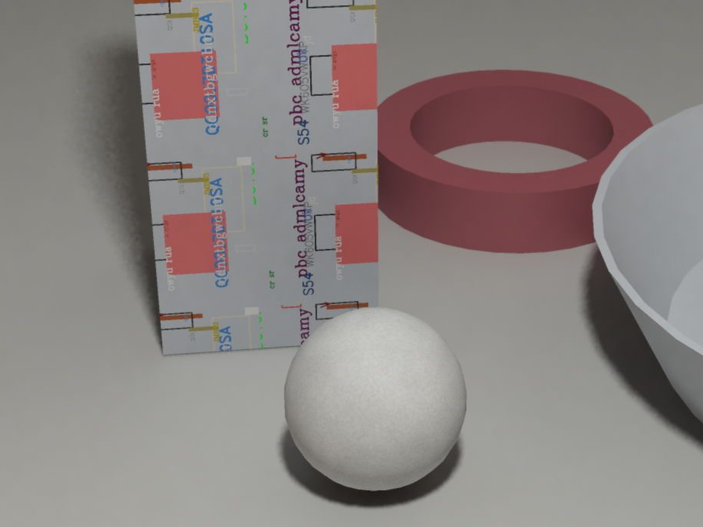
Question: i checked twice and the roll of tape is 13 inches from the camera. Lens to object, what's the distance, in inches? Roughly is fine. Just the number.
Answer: 13

